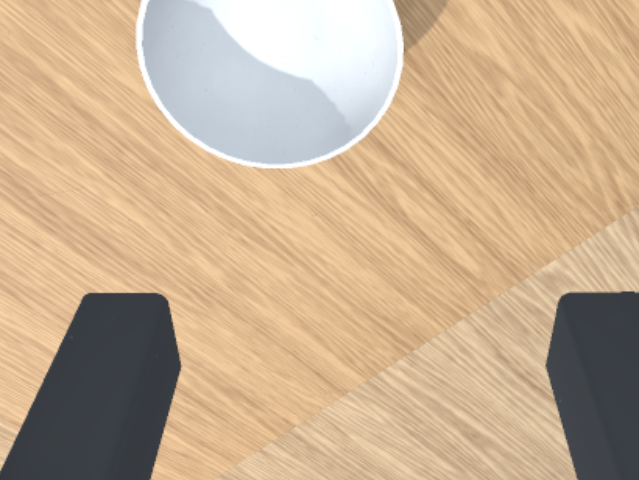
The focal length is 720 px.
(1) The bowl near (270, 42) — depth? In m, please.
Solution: 0.409 meters
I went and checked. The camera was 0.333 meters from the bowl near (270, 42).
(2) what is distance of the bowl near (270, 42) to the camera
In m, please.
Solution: 0.333 meters
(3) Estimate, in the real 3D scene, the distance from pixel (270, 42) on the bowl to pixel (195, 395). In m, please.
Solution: 0.251 meters
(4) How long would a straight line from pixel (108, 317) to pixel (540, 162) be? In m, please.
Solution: 0.329 meters
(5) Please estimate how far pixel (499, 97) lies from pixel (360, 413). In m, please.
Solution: 1.368 meters
